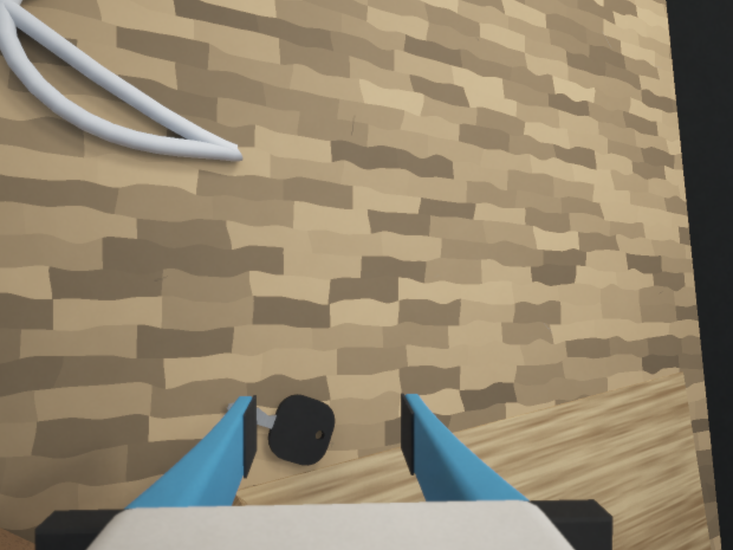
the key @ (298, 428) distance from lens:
0.19 m
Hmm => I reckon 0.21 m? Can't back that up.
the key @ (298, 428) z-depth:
0.19 m
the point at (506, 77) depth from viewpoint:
0.27 m
